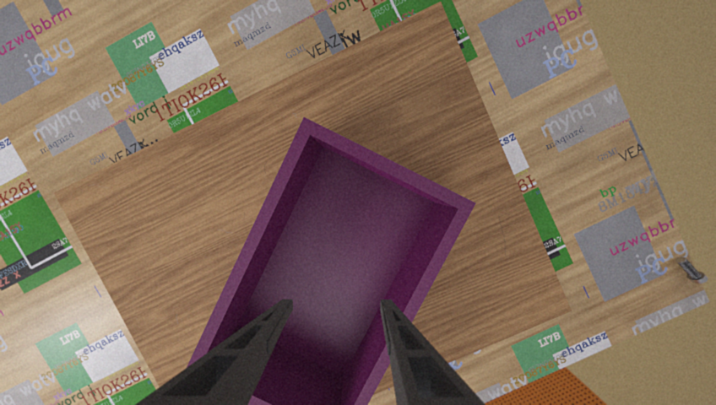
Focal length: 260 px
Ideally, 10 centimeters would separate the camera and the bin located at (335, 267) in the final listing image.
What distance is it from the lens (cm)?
Around 20.5 centimeters.
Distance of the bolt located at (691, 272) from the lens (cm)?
Around 19.7 centimeters.
